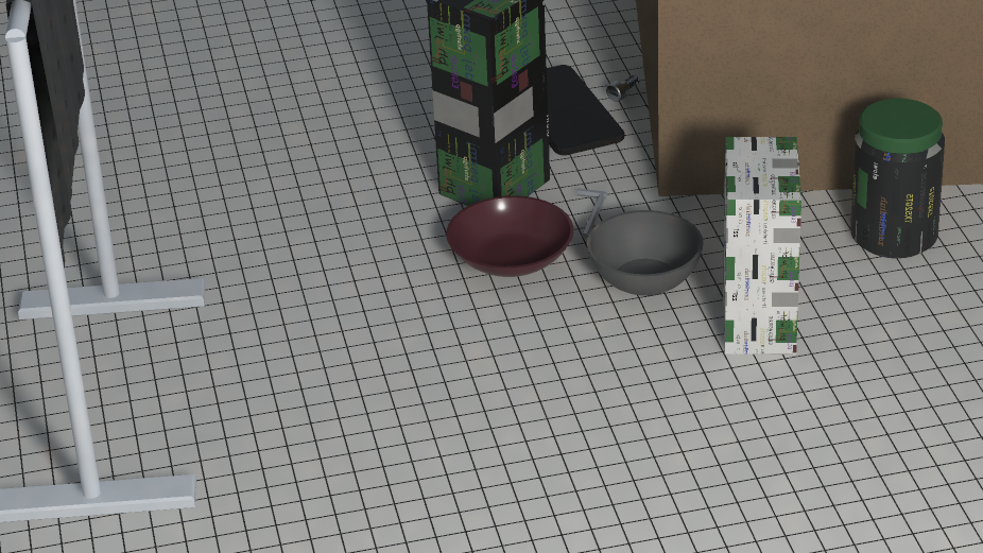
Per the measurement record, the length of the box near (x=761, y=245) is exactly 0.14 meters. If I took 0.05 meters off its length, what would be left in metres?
0.09 meters
